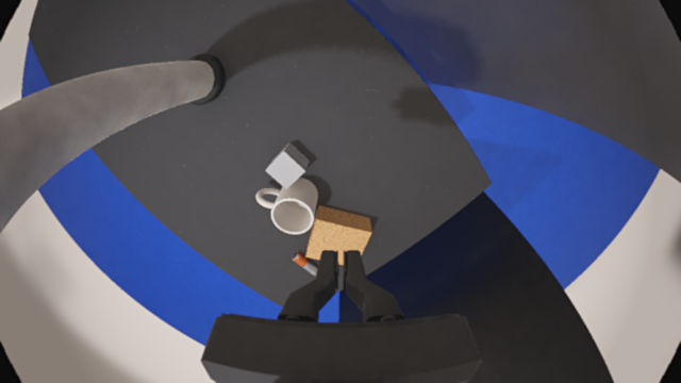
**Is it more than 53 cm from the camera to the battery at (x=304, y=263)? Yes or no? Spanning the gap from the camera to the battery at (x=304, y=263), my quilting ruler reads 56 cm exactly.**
yes

